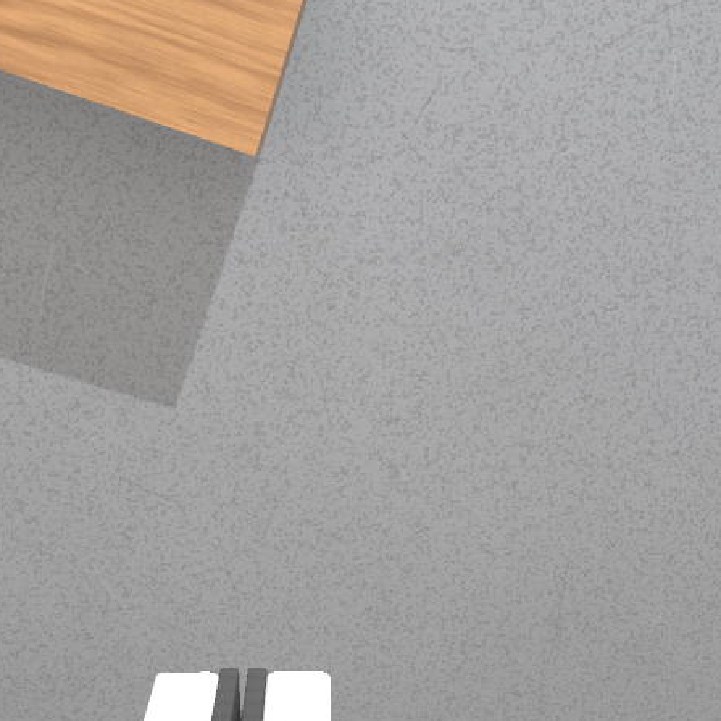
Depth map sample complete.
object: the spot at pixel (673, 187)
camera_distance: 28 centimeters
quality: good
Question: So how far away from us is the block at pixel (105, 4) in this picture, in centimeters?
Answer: Depth: 21 centimetres.

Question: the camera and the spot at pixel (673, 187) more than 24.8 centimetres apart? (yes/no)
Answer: Yes.

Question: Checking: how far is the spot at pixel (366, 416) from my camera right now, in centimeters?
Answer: 29.7 centimetres from the camera.

